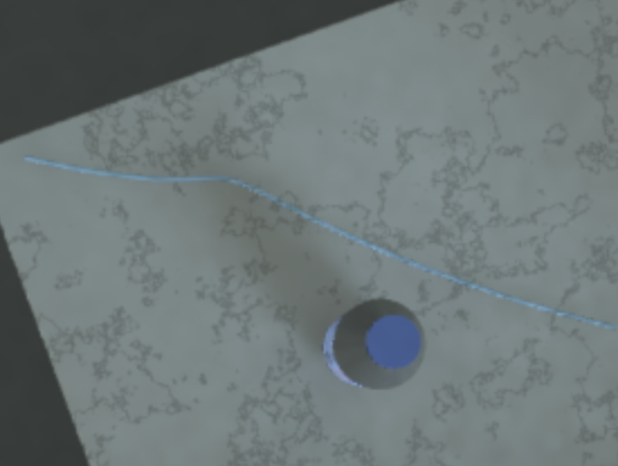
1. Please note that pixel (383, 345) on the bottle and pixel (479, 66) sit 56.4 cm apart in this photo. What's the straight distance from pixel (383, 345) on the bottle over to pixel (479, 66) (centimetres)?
56.4 cm
